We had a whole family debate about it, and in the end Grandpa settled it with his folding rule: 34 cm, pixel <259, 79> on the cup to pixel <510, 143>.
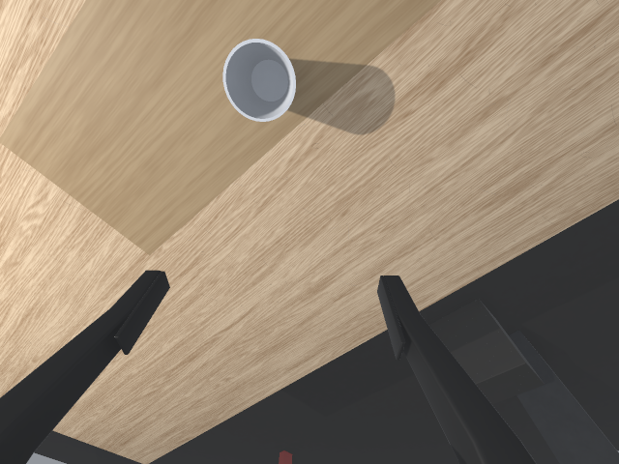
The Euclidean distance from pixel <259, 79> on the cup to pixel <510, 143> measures 34 cm.
